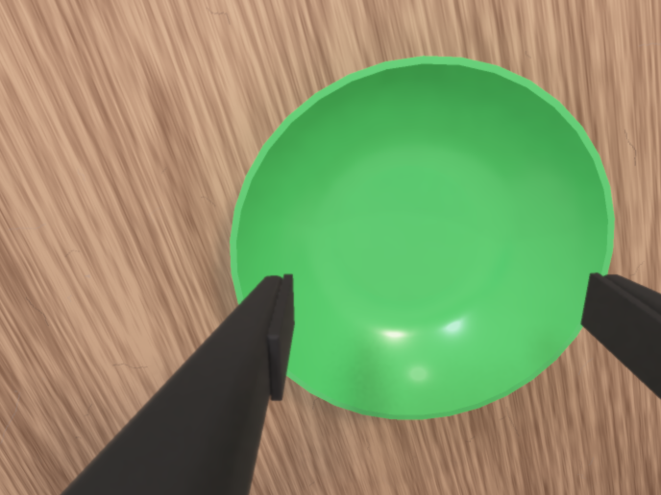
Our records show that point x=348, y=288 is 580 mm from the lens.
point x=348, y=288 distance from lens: 580 mm
